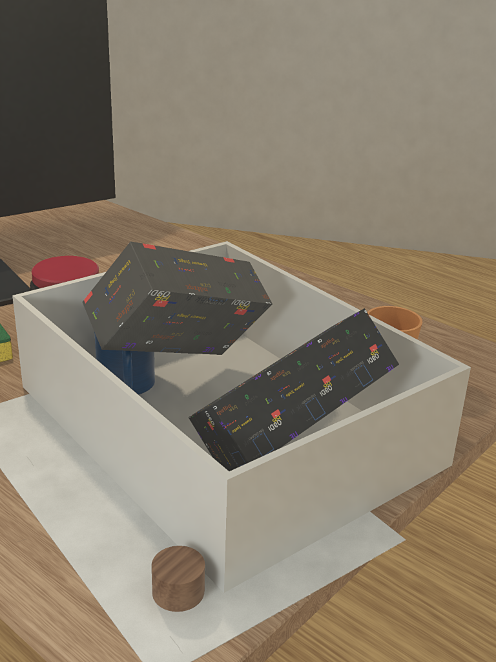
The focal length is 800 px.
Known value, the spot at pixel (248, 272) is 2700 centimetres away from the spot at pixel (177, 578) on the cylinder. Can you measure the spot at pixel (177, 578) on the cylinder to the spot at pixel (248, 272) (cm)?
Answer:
2700 centimetres can't be right. It looks like about 38.1 centimetres.
